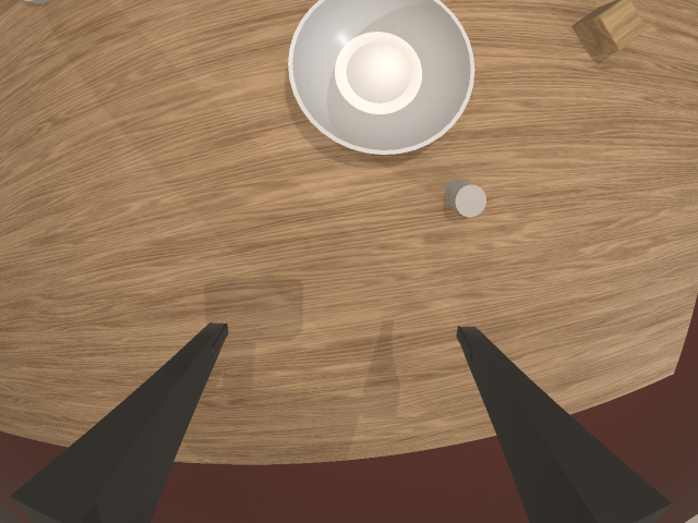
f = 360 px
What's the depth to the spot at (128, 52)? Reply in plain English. Roughly 24.2 cm from the viewpoint.
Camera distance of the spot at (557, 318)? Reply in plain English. Roughly 33.3 cm from the viewpoint.
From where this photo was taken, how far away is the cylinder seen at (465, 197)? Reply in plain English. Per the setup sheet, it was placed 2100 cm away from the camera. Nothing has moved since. 2100 cm can't be right. It looks like about 25.8 cm.
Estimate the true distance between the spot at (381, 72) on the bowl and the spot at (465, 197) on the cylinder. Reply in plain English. Just about 11.6 cm.
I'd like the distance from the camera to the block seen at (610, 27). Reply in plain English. The depth is 19.3 cm.
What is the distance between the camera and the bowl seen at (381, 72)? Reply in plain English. Its depth is about 25.2 cm.
